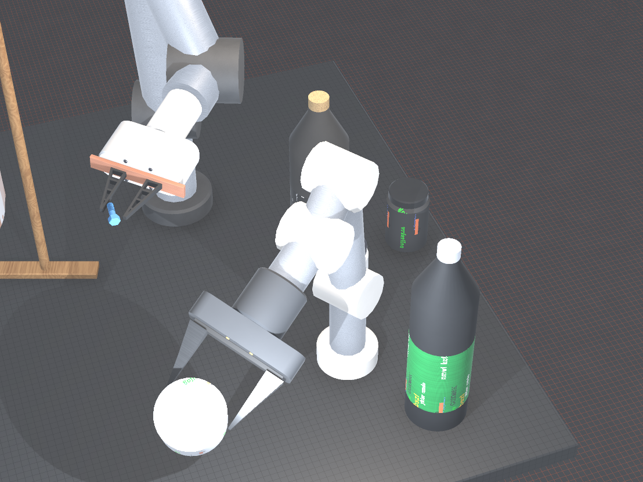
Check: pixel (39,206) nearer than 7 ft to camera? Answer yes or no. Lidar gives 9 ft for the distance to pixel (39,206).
No.
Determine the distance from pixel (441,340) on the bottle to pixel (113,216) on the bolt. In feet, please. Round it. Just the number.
2
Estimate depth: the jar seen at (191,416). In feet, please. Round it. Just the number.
6
